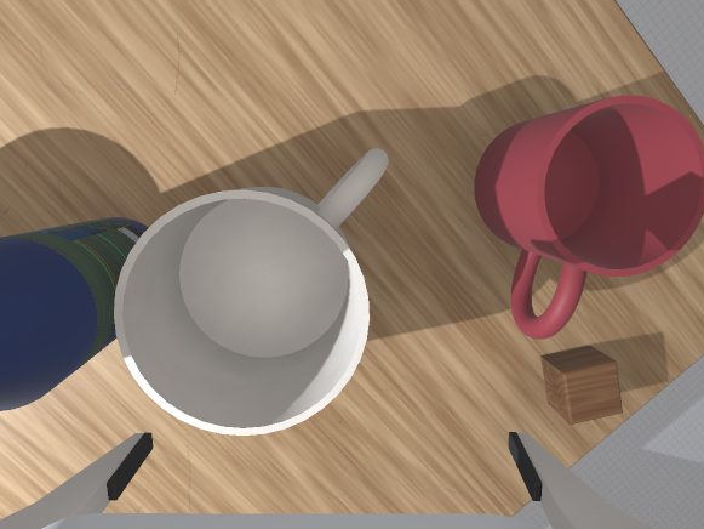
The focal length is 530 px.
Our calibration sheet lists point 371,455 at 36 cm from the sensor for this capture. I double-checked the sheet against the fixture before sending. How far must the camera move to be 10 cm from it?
26 cm
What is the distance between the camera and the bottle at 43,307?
18.8 cm
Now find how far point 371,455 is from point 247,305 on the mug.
13.4 cm
